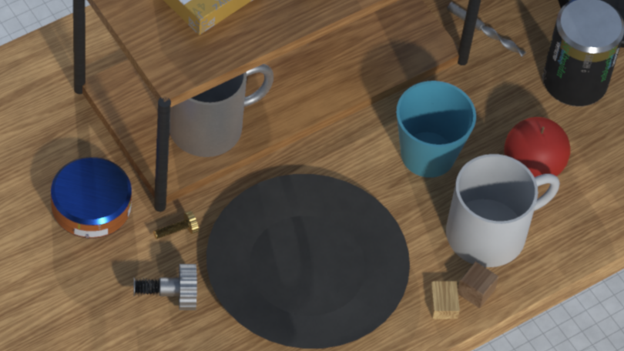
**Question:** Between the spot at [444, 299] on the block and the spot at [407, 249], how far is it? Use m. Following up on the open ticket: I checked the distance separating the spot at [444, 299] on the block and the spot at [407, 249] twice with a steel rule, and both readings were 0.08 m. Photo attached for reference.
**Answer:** 0.08 m

